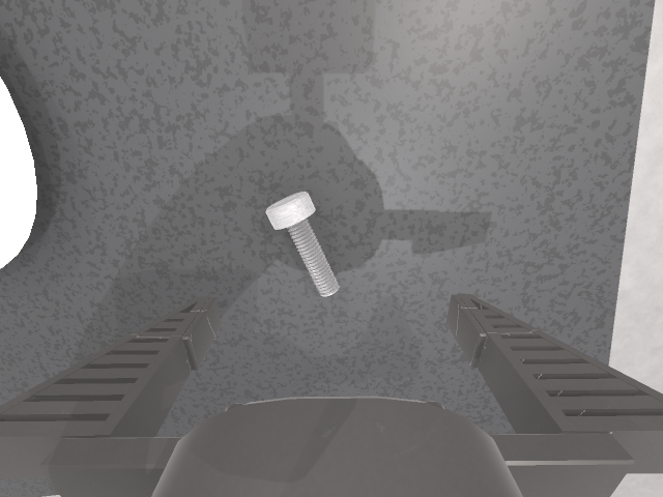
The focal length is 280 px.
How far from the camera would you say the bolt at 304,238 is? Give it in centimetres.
about 13.9 cm
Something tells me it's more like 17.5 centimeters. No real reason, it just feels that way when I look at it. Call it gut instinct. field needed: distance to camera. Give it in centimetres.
about 13.9 cm
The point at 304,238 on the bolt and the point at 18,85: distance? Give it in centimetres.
about 15.5 cm
